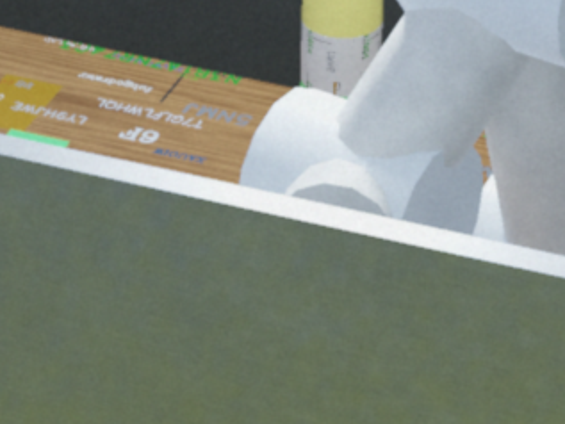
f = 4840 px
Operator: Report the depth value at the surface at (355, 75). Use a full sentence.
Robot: Seen from the camera, the surface at (355, 75) lies at a depth of 362 centimetres.
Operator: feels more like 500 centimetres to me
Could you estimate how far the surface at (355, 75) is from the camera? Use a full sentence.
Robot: The camera sees the surface at (355, 75) at a depth of 362 centimetres.
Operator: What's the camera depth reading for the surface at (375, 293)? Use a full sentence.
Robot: Relative to the camera, the surface at (375, 293) sits at a depth of 270 centimetres.
